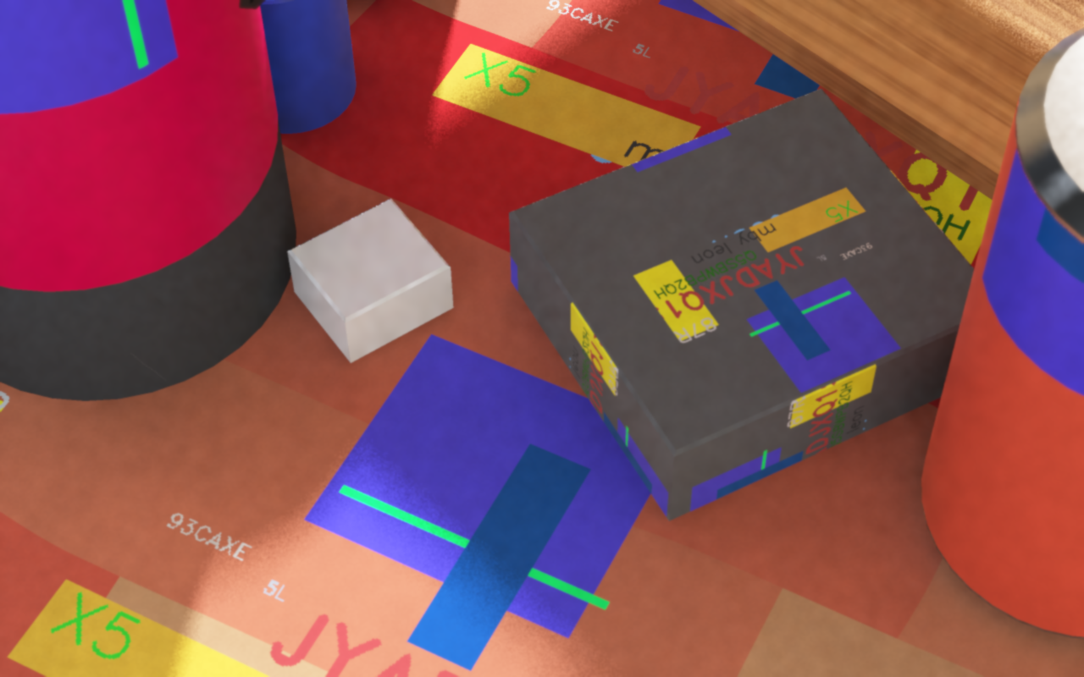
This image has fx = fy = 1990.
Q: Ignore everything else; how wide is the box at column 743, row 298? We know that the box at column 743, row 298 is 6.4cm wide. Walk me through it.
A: True size ≈ 6.4 cm (from the question)
Answer: 6.4 cm
